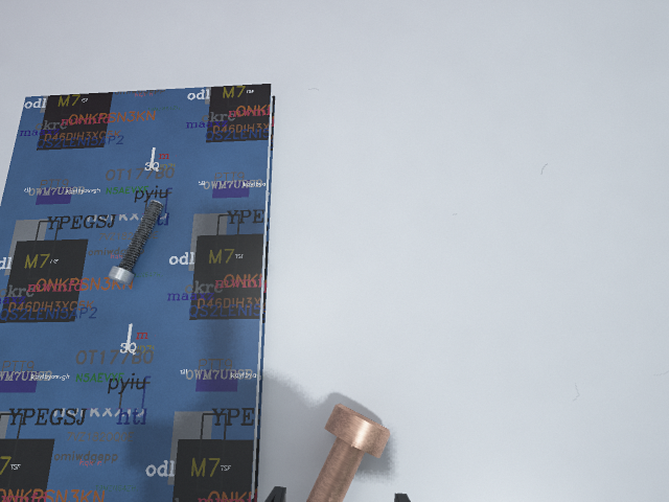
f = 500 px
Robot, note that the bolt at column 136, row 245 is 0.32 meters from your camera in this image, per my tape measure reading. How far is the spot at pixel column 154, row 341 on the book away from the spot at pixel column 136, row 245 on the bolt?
I get 0.062 meters.

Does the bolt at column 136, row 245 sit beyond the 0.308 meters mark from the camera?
yep

